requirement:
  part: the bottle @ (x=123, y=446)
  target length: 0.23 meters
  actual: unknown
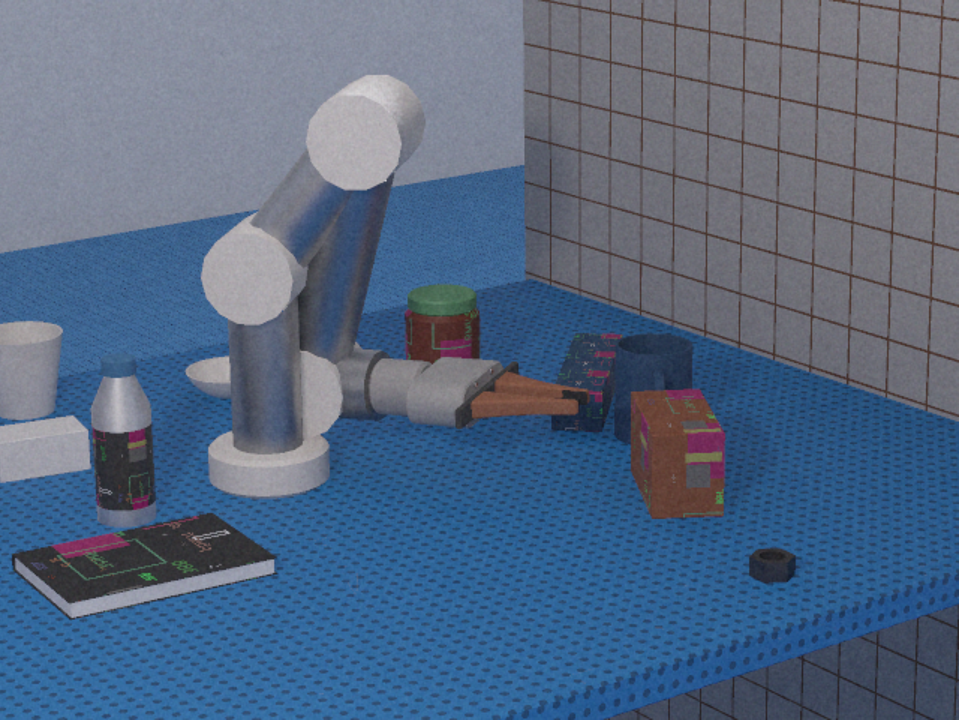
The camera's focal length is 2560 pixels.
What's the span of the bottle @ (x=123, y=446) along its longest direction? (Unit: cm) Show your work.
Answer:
Distance ≈ 219.0 cm
Edges: (117, 353), (127, 525)
Size in pixels = √((127 − 117)² + (525 − 353)²) = 172 px
Physical size = distance × size in pixels ÷ focal length = 219.0 × 172 ÷ 2560 = 14.7 cm
